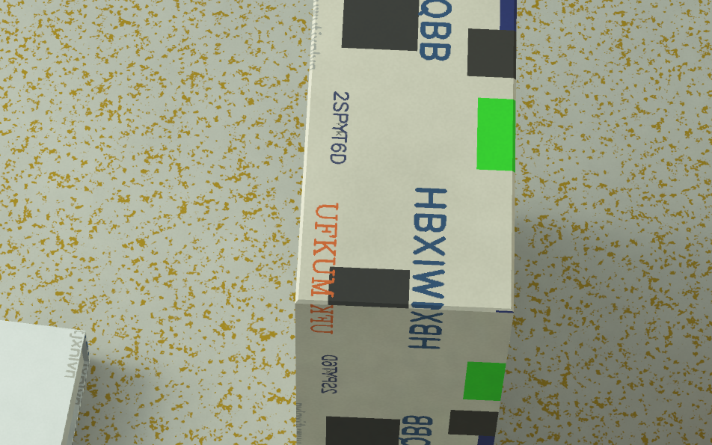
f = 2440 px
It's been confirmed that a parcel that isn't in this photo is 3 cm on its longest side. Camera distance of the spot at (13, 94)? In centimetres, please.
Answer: 100
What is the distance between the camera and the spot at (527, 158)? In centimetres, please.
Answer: 99
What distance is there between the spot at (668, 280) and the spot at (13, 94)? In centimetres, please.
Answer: 28
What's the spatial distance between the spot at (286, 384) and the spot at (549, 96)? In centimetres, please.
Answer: 17
